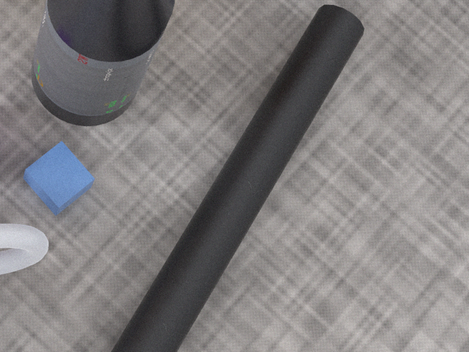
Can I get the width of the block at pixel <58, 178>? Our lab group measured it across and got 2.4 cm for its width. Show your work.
Physical size: about 2.4 cm, as given
So the width is 2.4 cm.
